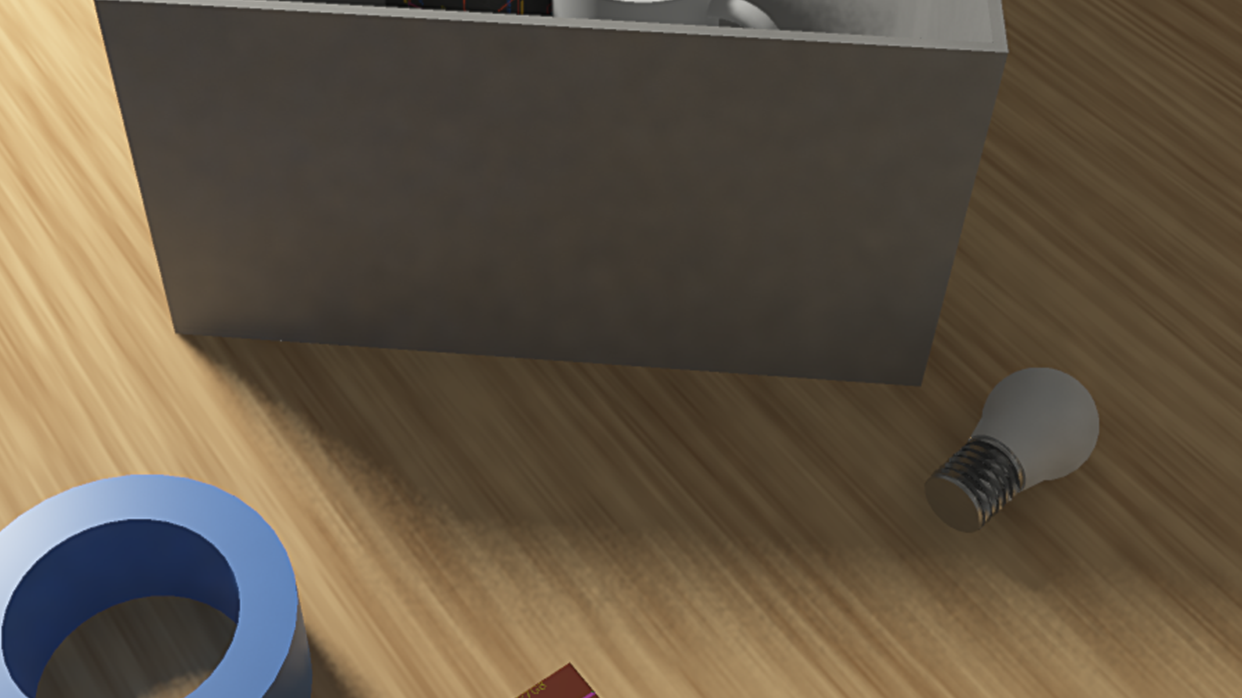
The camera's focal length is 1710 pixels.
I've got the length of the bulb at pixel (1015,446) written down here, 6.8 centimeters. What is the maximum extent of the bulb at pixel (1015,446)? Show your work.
Real size = 6.8 cm (from the question)
There's nothing to calculate: the length is 6.8 cm.
